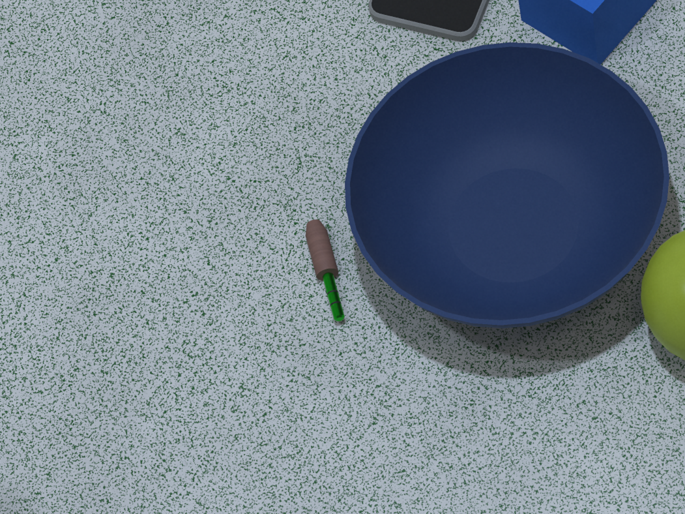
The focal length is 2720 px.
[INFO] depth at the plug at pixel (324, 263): 1.5 m.
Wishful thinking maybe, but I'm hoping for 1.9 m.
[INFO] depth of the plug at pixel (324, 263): 1.5 m.
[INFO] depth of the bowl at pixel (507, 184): 1.6 m.
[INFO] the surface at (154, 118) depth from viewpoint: 1.6 m.
